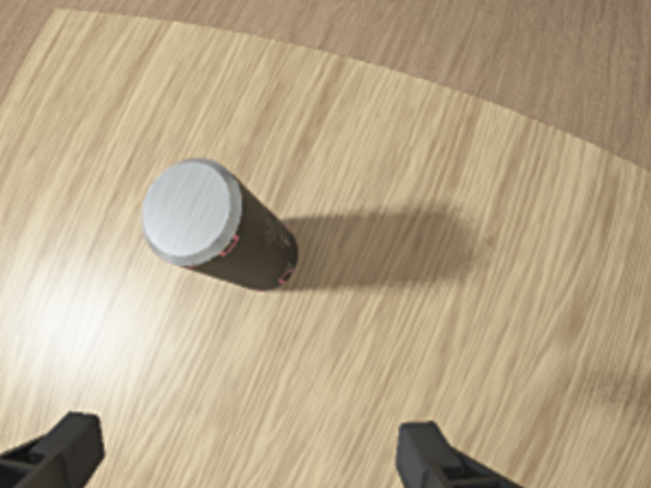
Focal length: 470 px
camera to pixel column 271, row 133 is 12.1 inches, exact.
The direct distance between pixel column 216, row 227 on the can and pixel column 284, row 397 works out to 5.5 inches.
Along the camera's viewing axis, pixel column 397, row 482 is 10 inches out.
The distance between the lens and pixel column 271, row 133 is 12.1 inches.
